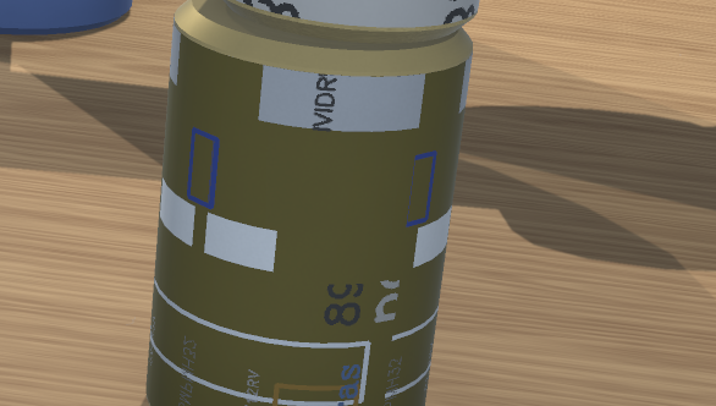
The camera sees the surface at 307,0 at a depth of 42 centimetres.
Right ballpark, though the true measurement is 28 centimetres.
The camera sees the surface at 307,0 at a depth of 28 centimetres.
